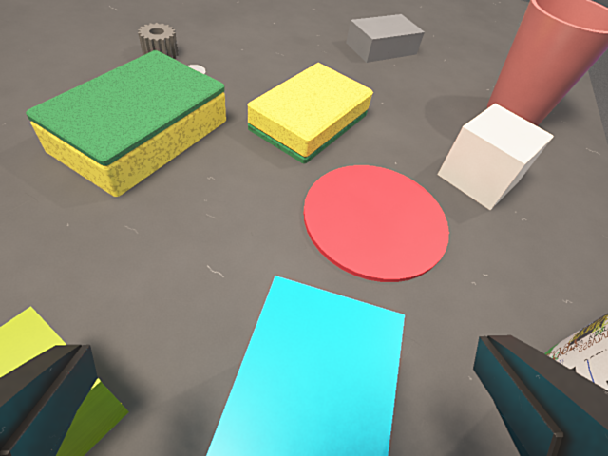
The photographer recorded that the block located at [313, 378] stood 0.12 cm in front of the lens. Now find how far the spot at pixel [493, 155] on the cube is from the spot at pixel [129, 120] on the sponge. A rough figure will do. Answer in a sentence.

That's roughly 0.23 m.

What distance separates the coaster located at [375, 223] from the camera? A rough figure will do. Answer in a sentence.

That's 0.25 m.

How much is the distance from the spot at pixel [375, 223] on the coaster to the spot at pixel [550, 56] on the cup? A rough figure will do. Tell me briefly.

Approximately 0.19 m.

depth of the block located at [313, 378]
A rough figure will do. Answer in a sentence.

Roughly 0.12 m. The 0.12 cm figure must have the wrong number or unit.

